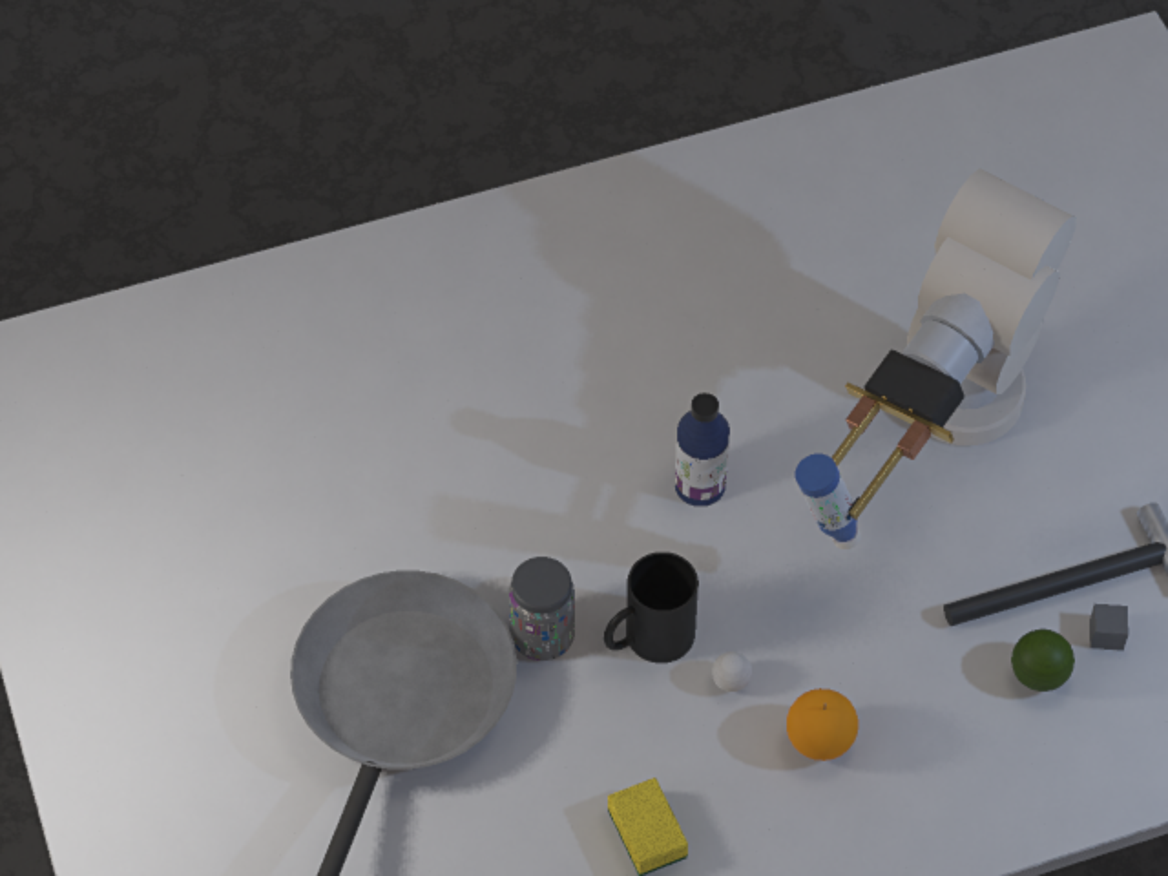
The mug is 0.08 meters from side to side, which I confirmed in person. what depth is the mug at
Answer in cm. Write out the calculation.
Real size ≈ 8.0 cm (given)
Edge pixels: (626, 596), (696, 617)
Apparent size = sqrt((696 - 626)^2 + (617 - 596)^2) = 73 px
Focal length ≈ 2950 px
Depth = focal length * real size / apparent size = 2950 * 8.0 / 73 = 323.3 cm
